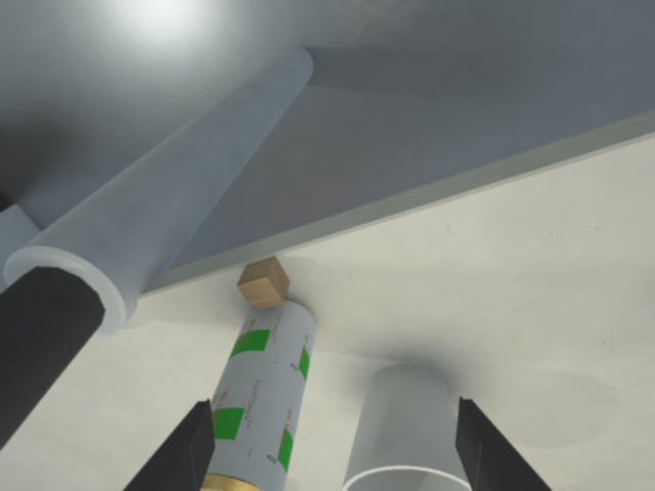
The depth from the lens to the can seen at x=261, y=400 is 227 mm.
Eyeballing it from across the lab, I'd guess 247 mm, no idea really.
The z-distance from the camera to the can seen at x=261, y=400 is 227 mm.
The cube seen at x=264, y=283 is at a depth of 266 mm.
